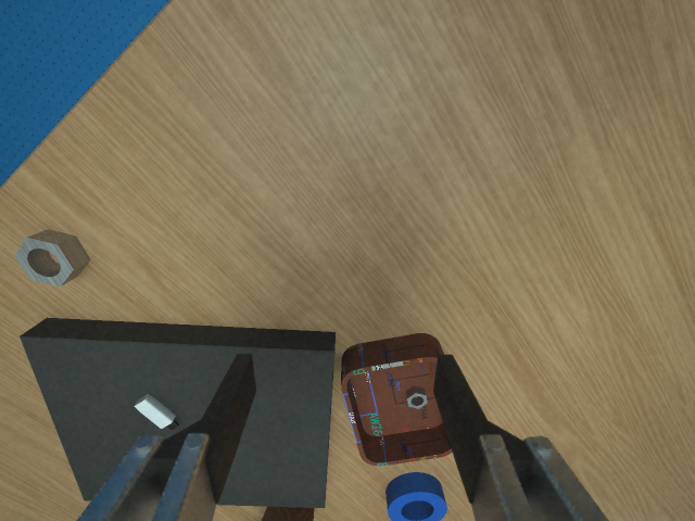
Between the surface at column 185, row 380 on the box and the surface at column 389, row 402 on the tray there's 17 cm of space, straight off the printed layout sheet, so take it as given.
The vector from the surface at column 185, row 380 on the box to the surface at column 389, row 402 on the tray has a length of 17 cm.
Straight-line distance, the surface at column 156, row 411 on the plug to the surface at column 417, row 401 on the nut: 21.1 cm.
